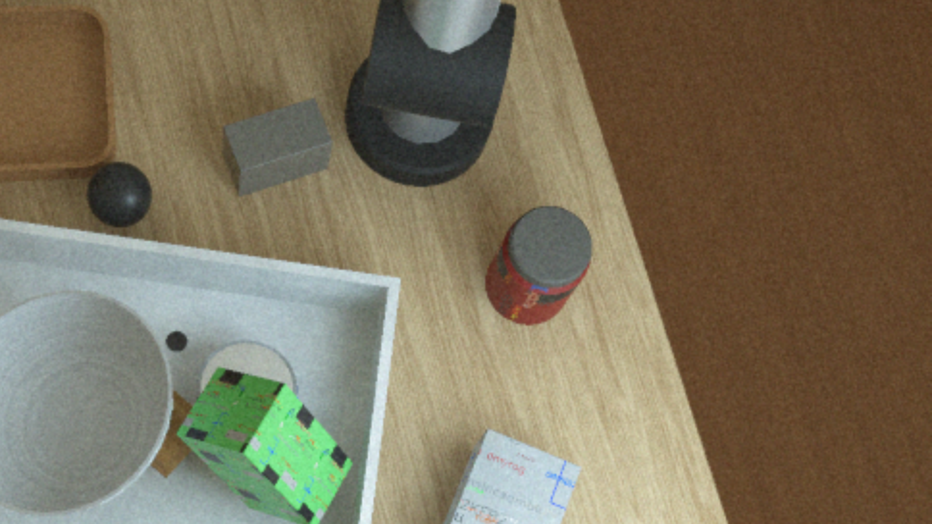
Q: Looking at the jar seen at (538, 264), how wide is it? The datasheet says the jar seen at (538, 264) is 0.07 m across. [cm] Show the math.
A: Real span = 7.0 cm (from the question)
No estimate is needed, so the answer is 7.0 cm.
